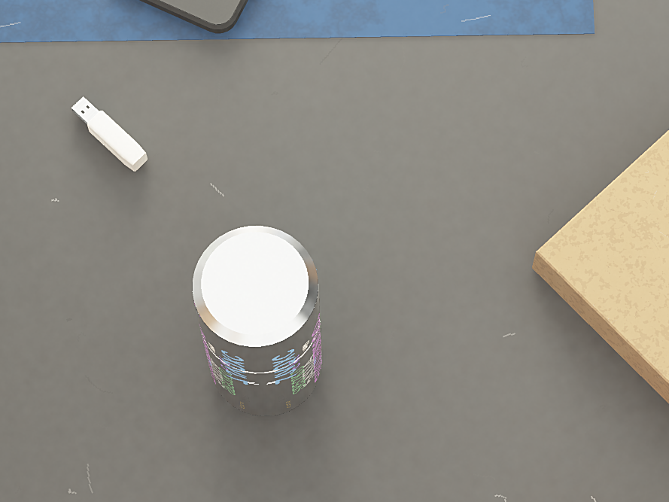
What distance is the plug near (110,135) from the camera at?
44.4 in
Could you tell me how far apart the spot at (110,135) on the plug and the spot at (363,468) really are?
8 in
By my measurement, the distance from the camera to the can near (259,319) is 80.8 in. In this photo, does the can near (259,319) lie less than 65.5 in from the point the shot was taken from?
Nope
